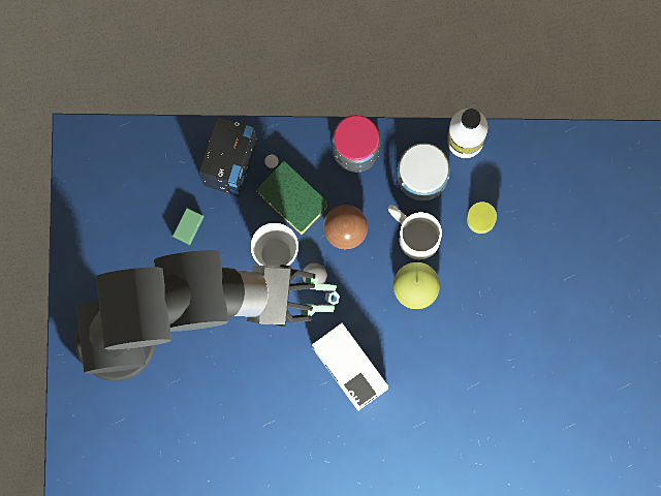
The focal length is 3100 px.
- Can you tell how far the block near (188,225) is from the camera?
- 501 centimetres.
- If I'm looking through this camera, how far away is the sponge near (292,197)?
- 500 centimetres.
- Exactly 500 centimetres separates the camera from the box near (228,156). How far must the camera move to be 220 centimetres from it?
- 280 centimetres.
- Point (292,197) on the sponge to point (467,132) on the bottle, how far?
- 33 centimetres.
